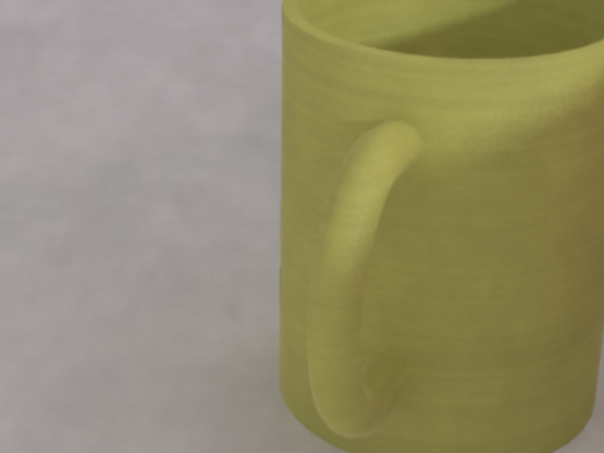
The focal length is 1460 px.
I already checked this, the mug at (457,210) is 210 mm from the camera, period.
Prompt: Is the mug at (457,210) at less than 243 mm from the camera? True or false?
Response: true

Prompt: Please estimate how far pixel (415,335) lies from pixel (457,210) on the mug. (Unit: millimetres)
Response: approx. 22 mm

